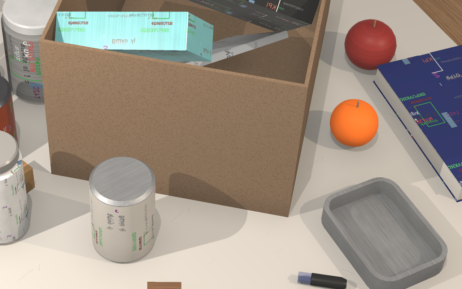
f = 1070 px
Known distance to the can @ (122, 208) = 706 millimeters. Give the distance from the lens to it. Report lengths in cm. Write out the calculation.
Distance from the camera ≈ 70.6 cm (as stated)
No estimate is needed, so the answer is 70.6 cm.
